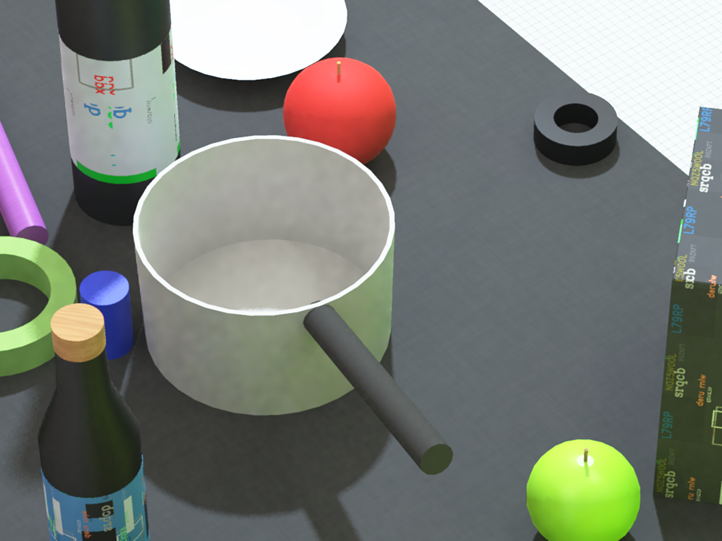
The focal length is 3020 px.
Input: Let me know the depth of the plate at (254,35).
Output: 2.24 m
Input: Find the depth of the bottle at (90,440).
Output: 1.74 m
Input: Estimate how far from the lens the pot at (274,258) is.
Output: 2.07 m
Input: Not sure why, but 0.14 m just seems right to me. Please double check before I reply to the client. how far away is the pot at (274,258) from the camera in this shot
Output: 2.07 m
